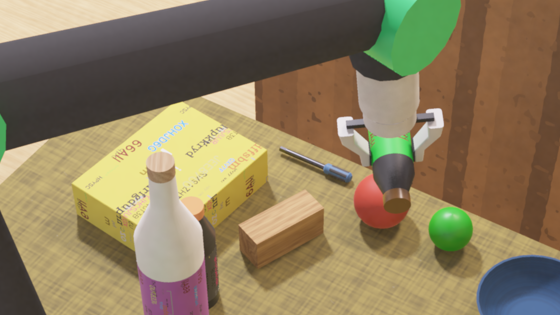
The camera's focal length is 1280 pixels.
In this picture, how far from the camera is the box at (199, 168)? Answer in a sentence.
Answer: The range from the camera to the box at (199, 168) is 1670 millimeters.
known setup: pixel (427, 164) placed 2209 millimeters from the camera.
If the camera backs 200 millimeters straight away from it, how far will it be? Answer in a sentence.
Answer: That comes to 2409 millimeters.
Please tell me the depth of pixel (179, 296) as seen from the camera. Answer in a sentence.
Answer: Pixel (179, 296) has a depth from the camera of 1438 millimeters.
